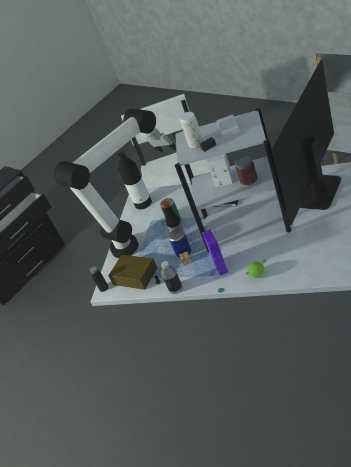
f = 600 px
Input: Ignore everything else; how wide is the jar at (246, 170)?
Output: 0.07 m
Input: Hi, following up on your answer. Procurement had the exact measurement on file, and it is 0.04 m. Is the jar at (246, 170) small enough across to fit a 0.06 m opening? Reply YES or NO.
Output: YES
